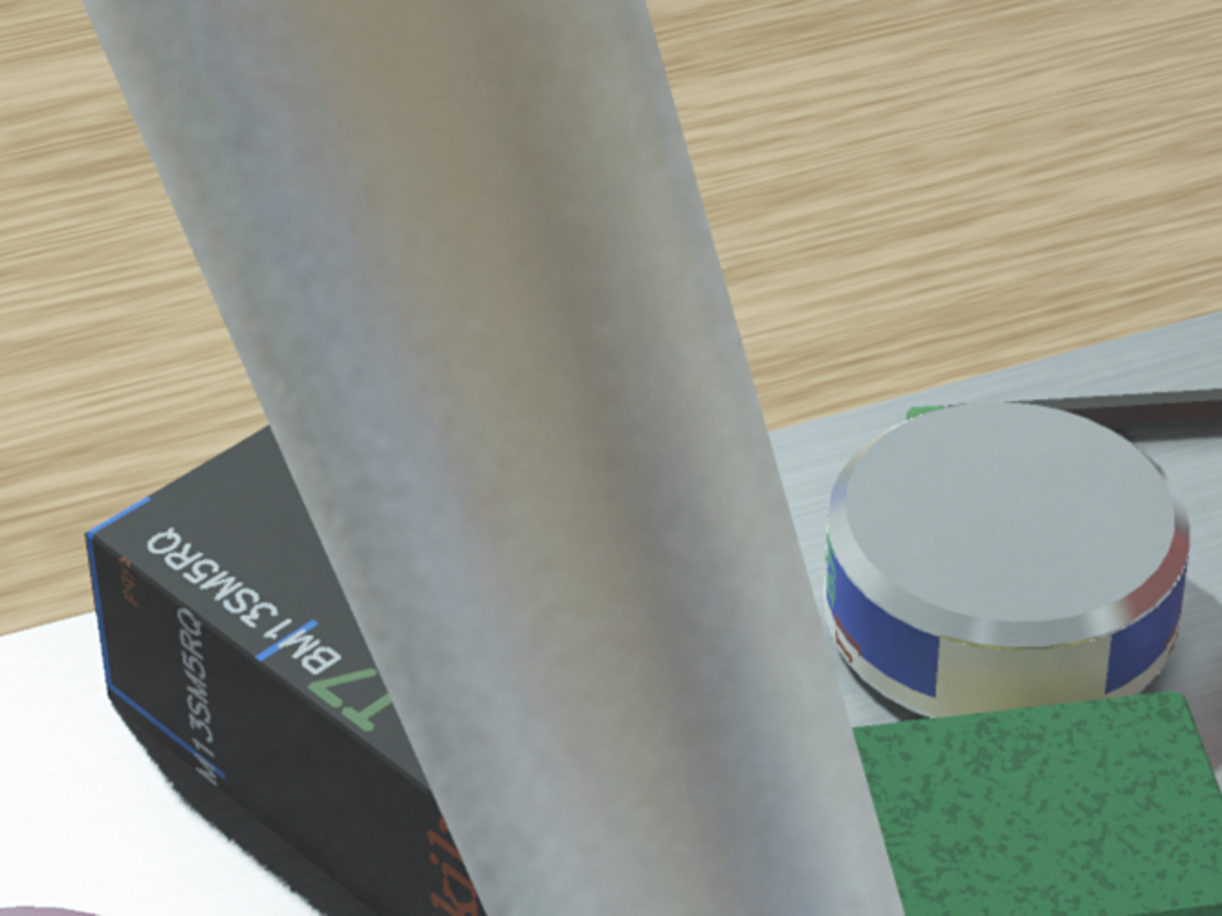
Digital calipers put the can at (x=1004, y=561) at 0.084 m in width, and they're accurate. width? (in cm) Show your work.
True size = 8.4 cm (your figure)
There's nothing to calculate: the width is 8.4 cm.
